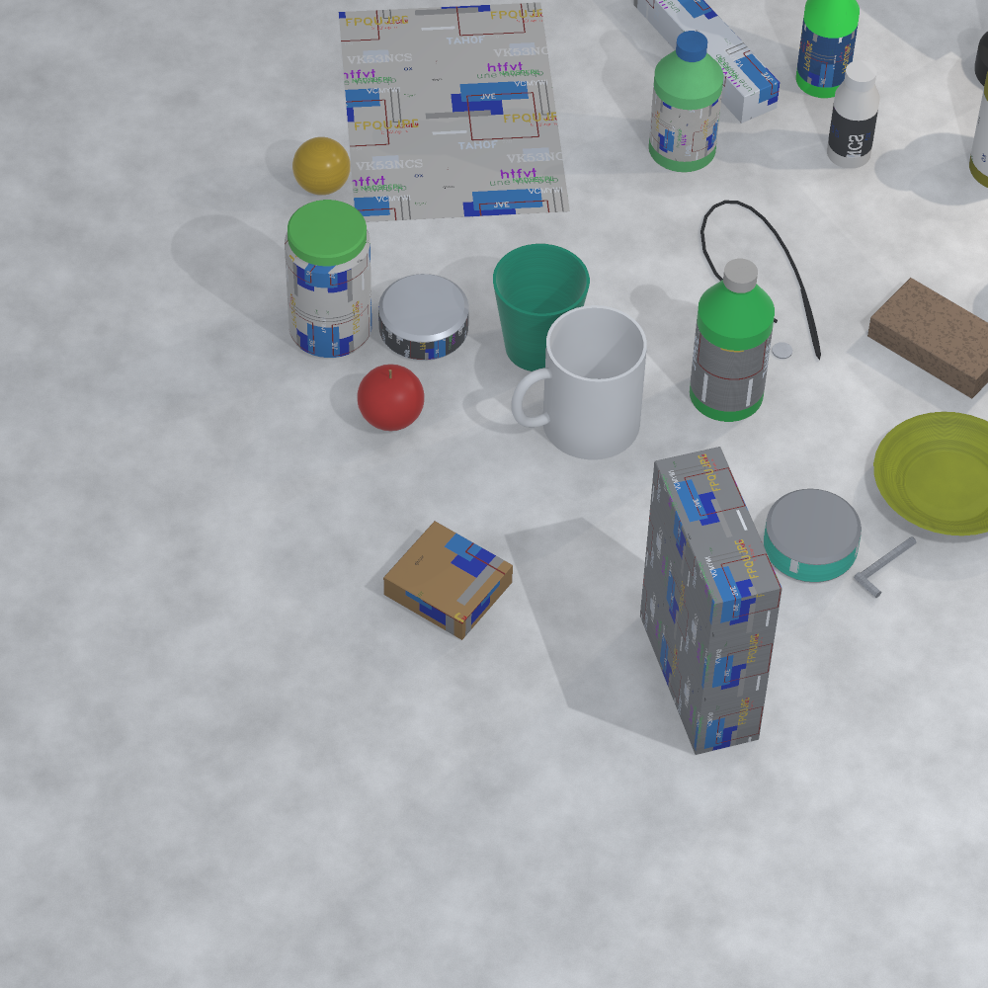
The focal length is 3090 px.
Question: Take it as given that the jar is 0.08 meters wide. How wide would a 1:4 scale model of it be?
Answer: 0.02 meters

